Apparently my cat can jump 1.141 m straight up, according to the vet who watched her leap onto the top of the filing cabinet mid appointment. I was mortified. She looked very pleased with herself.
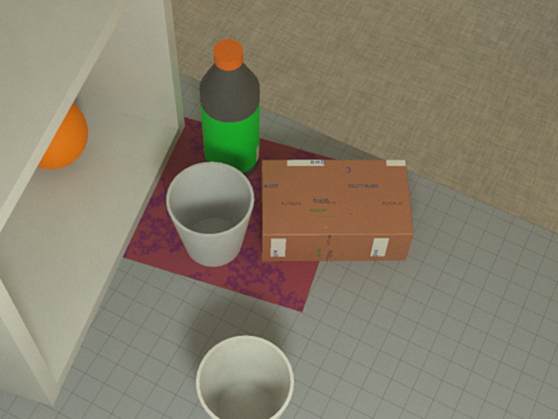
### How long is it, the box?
0.159 m

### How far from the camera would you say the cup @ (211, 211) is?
1.023 m

